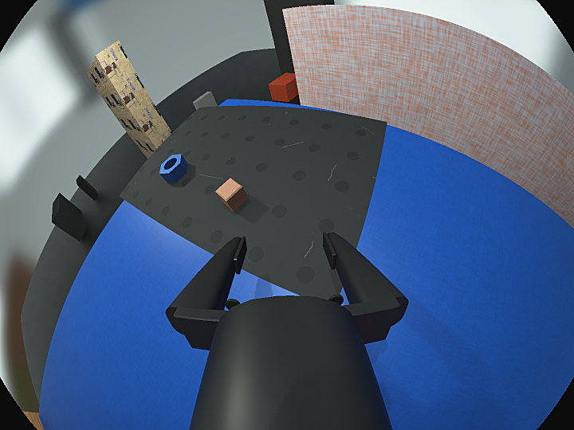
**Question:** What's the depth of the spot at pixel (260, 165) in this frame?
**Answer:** It's roughly 25.2cm from the lens.

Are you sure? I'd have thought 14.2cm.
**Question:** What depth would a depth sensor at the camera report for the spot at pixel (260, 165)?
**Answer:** The spot at pixel (260, 165) sits about 25.2cm away.

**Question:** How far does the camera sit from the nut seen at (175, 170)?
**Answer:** Depth: 26cm.

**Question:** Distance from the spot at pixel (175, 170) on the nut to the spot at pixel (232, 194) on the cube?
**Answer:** About 12.5cm, straight-line.

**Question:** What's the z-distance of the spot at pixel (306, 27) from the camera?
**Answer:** The spot at pixel (306, 27) sits about 39.9cm away.

